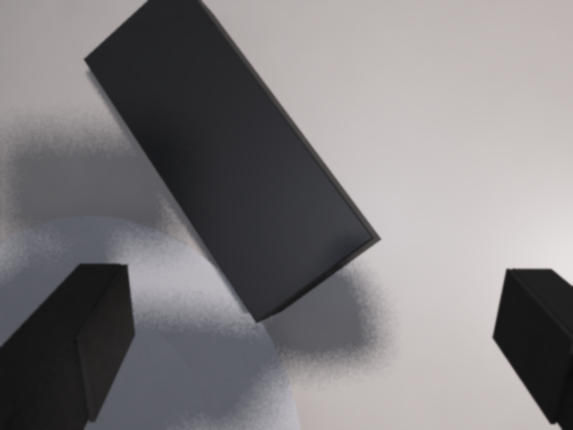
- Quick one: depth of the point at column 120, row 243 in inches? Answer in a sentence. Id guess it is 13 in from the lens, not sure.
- The point at column 120, row 243 has a depth from the camera of 11.1 in.
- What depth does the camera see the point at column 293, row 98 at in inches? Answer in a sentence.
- The distance between the lens and the point at column 293, row 98 is 10.8 in.
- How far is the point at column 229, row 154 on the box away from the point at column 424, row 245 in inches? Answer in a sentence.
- The Euclidean distance from the point at column 229, row 154 on the box to the point at column 424, row 245 measures 4.2 in.
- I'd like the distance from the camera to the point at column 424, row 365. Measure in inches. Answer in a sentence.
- The depth at the point at column 424, row 365 is 9.7 in.
